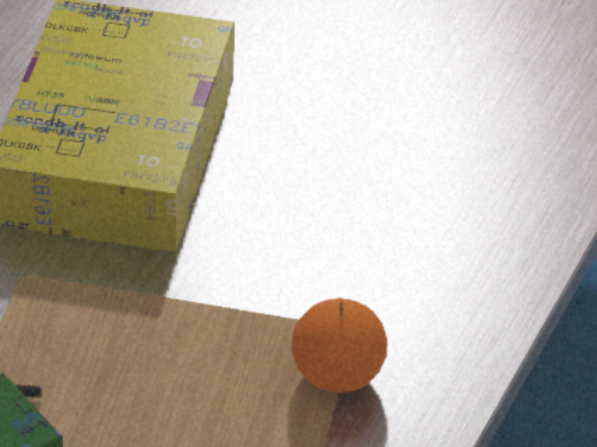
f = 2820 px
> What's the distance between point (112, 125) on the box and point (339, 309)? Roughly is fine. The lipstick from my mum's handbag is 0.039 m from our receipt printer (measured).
About 0.3 m
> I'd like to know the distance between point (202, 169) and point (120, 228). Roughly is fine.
About 0.1 m
